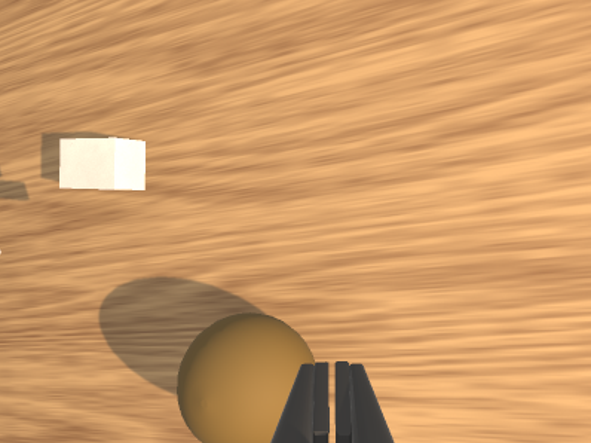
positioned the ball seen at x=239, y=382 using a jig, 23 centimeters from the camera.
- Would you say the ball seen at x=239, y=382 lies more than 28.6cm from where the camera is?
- no
